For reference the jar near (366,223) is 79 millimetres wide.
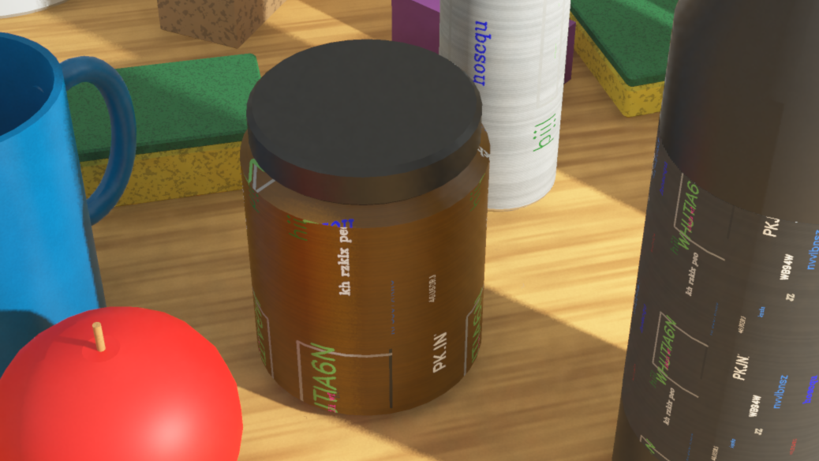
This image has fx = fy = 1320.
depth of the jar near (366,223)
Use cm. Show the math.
Physical size = 7.9 cm, as given
Edges: (245, 221), (486, 232)
Size in pixels = sqrt((486 - 245)^2 + (232 - 221)^2) = 241 px
Depth = focal length * physical size / size in pixels = 1320 * 7.9 / 241 = 43.3 cm
